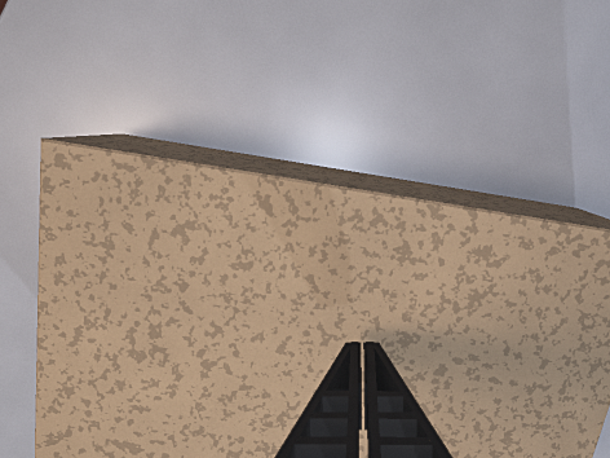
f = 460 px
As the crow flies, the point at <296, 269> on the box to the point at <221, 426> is 63 mm.
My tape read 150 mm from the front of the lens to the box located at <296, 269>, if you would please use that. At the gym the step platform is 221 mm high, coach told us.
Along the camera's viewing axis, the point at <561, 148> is 191 mm out.
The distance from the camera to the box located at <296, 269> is 150 mm.
